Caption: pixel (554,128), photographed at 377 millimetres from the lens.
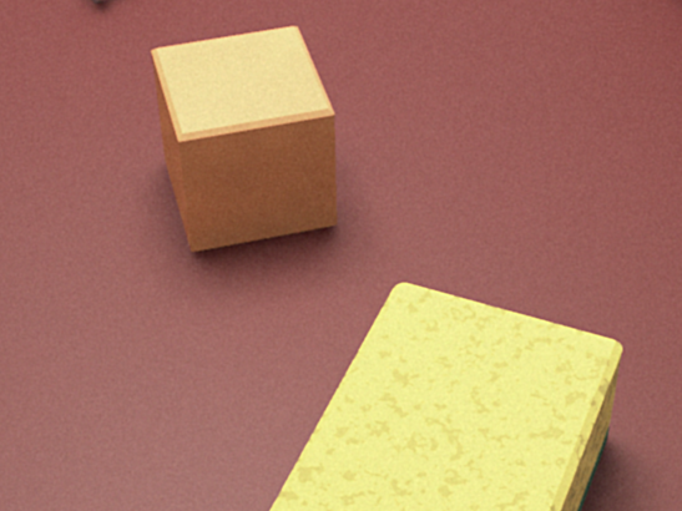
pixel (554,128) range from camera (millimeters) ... 377
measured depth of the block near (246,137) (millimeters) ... 327
